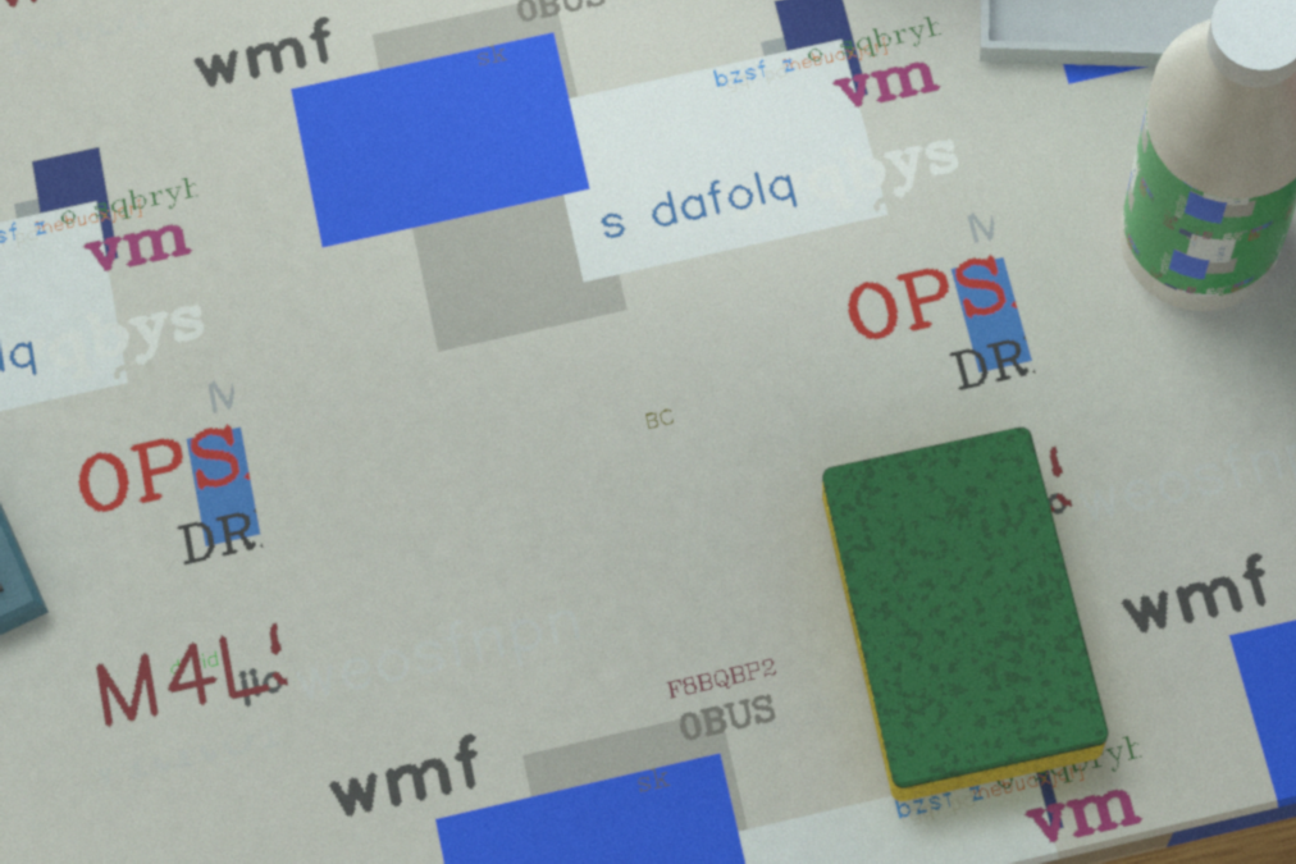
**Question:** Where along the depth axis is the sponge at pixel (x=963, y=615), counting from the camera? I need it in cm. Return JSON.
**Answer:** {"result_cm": 108.6}

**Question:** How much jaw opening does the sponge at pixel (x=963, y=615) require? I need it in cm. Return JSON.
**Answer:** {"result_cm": 7.4}

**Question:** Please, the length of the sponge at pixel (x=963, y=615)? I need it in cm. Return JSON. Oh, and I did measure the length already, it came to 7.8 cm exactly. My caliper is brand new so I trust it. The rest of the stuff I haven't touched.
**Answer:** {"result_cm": 7.8}

